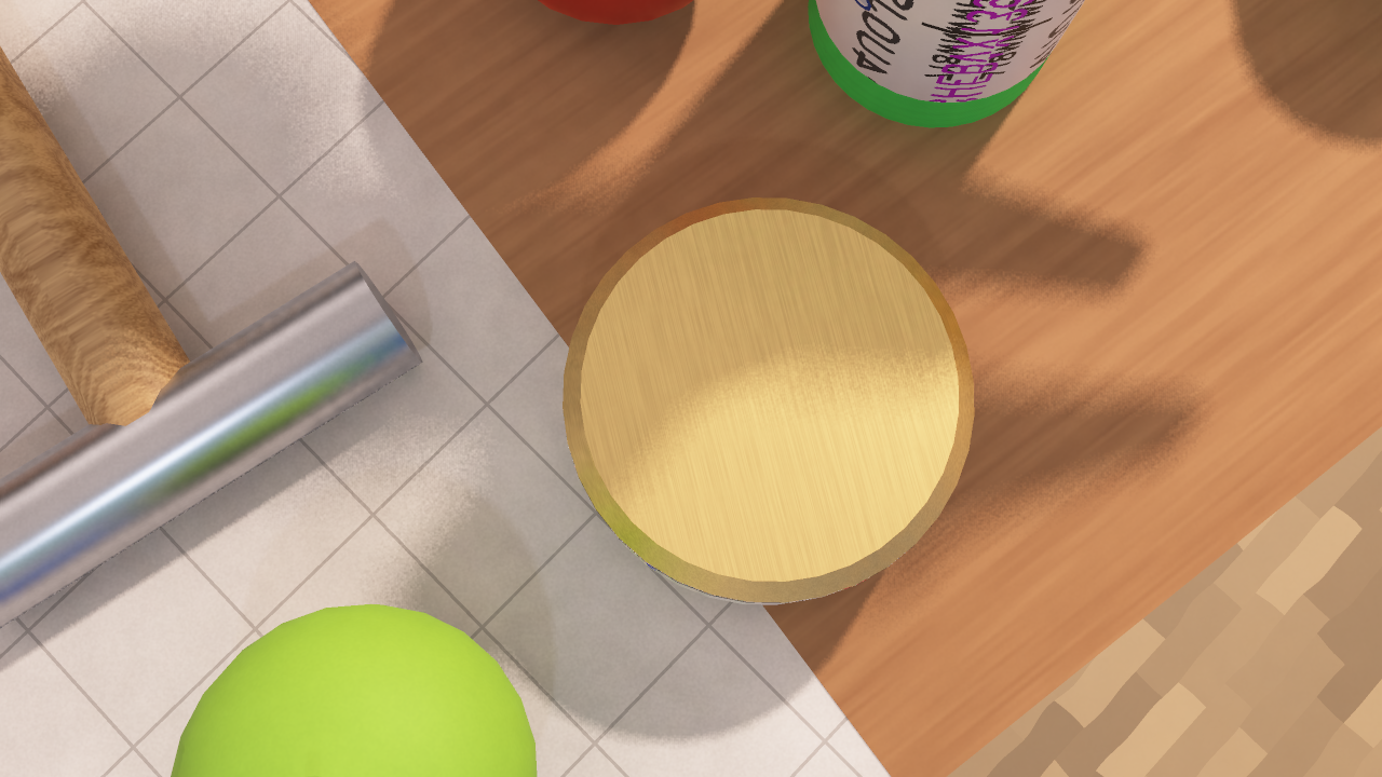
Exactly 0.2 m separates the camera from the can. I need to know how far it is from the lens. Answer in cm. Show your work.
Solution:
Depth = 20.0 cm, as given
So the depth is 20.0 cm.
